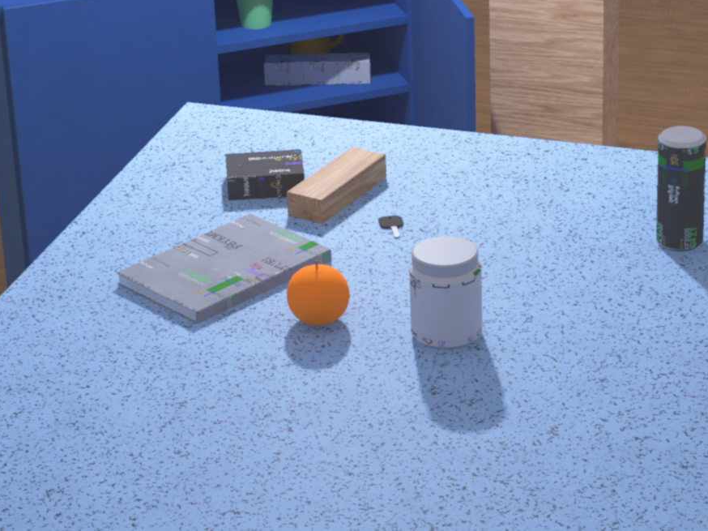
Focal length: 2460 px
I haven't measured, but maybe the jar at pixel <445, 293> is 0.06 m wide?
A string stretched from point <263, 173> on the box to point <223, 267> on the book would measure 0.21 m.
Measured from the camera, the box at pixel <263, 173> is 2.9 m away.
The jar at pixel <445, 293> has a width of 0.07 m.
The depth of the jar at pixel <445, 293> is 2.53 m.
